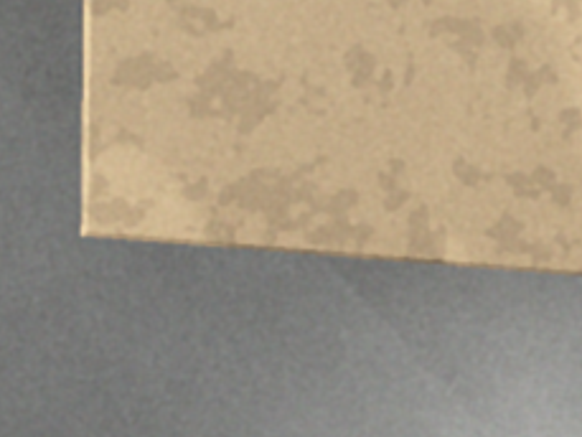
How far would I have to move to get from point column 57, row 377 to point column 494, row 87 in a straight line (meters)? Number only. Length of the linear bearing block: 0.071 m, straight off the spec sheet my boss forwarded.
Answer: 0.145
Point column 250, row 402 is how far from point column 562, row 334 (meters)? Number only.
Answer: 0.07
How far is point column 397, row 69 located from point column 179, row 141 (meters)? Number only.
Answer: 0.024
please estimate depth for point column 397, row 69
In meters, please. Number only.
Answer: 0.109
